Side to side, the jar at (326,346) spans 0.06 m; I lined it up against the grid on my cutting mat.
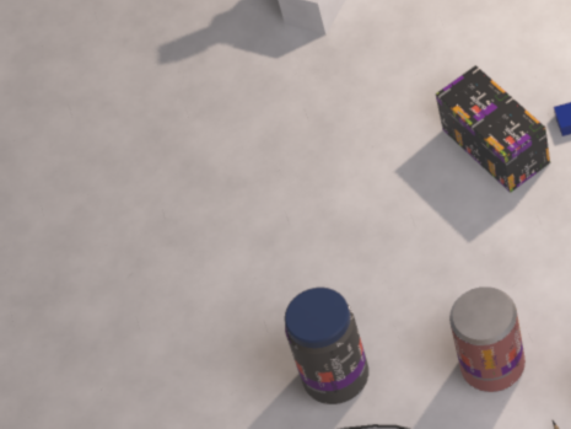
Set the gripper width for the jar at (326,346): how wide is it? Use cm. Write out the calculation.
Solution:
Physical size = 6.0 cm (given)
Answer: 6.0 cm
